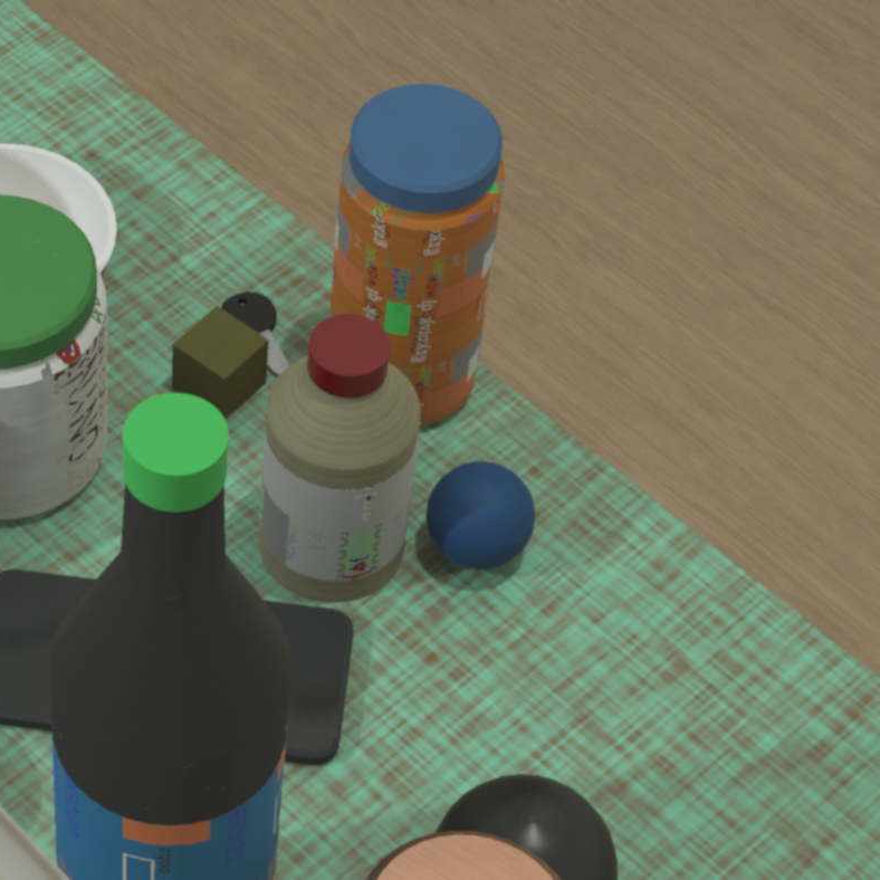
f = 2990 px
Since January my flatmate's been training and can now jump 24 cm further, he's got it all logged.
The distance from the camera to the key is 127 cm.
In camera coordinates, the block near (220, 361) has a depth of 122 cm.
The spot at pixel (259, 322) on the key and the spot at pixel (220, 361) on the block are 5 cm apart.
